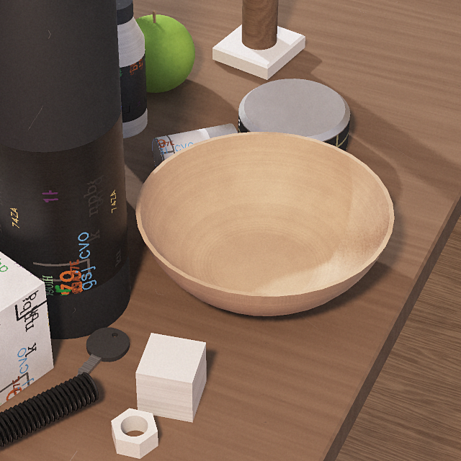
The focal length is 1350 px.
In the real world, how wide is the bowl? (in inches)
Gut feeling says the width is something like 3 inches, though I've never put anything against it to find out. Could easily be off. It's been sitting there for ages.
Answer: 6.6 inches.
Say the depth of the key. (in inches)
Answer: 34.7 inches.
